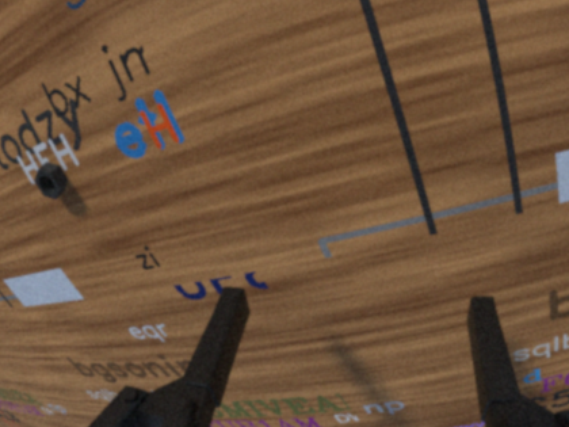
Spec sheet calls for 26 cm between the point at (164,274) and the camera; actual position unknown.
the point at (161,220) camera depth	18 cm
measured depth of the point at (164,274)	19 cm
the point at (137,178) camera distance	17 cm
